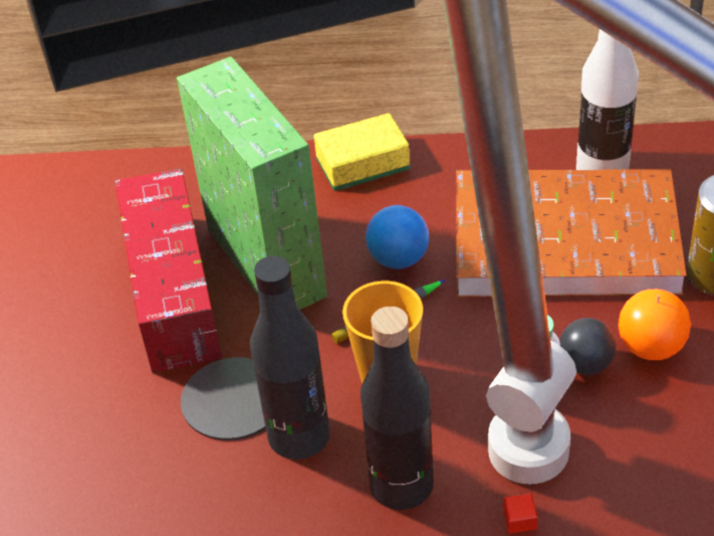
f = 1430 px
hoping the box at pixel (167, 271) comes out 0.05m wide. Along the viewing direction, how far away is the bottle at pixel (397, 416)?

The camera is 1.22m from the bottle at pixel (397, 416).

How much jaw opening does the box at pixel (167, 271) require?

It measures about 0.07m.

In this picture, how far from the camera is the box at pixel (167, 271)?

Maybe 1.41m.

